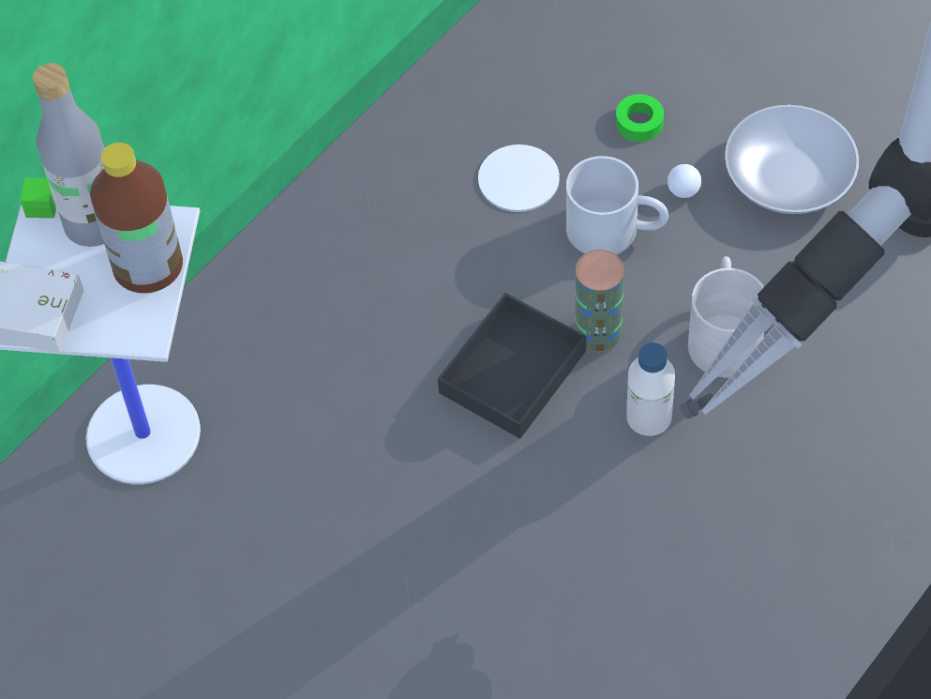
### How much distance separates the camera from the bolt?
227 cm.

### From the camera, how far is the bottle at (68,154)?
210 cm.

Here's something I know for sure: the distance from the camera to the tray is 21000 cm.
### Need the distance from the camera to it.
That 21000 cm doesn't fit this picture. I'd estimate 251 cm.

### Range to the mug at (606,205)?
263 cm.

